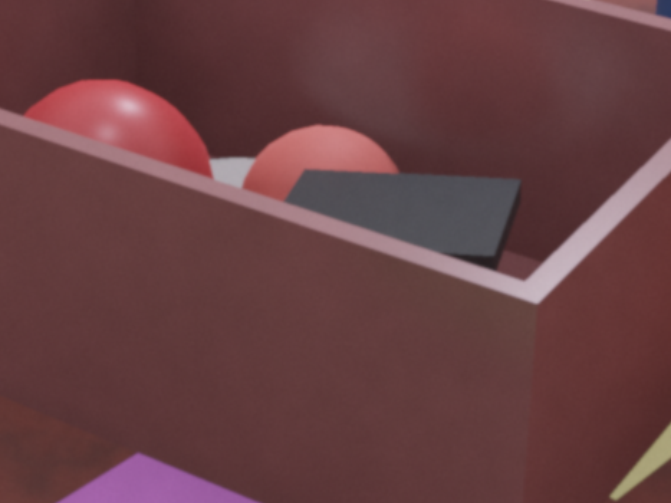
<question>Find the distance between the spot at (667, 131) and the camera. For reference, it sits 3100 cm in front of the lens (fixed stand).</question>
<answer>Roughly 84.7 cm. The 3100 cm figure must have the wrong number or unit.</answer>
